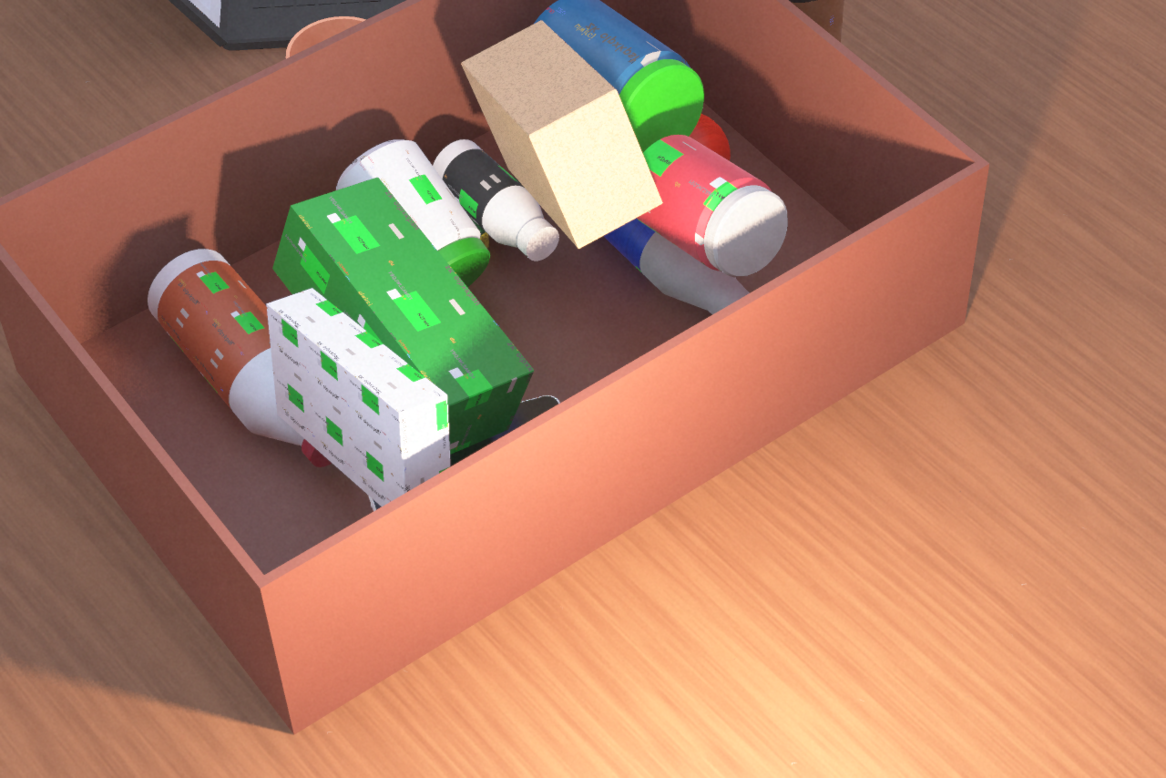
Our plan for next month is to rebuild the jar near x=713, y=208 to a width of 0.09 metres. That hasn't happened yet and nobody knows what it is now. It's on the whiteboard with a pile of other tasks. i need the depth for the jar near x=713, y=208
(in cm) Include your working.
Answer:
Physical span ≈ 7.1 cm
Edges: (682, 248), (734, 164)
Span in pixels = √((734 - 682)² + (248 - 164)²) = 99 px
Focal length ≈ 2280 px
Distance from the camera = focal length × physical span / span in pixels = 2280 × 7.1 / 99 = 163.5 cm
